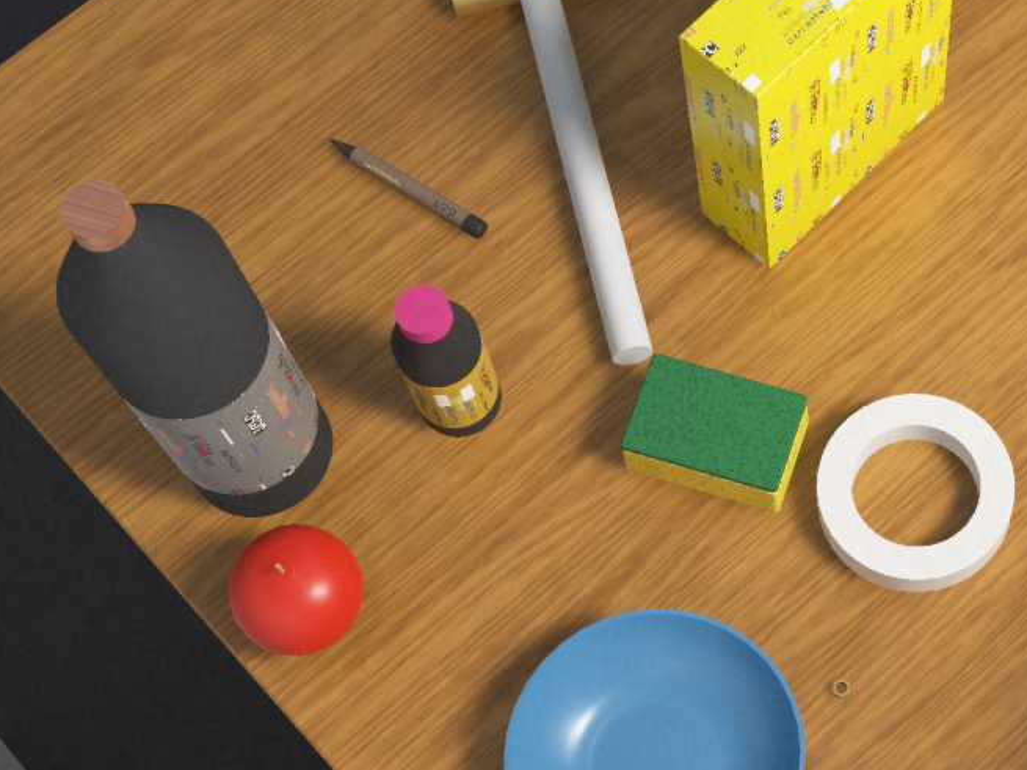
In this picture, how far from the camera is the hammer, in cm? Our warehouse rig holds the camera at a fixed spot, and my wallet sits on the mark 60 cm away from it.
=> 134.7
